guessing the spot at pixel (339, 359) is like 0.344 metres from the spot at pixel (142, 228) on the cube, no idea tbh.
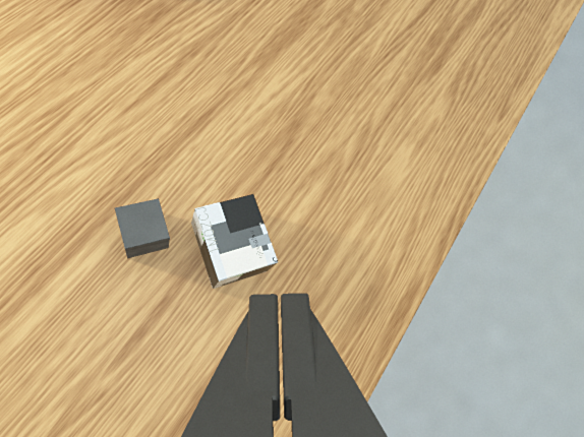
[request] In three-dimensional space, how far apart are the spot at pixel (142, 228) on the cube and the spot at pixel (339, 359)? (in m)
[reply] 0.279 metres
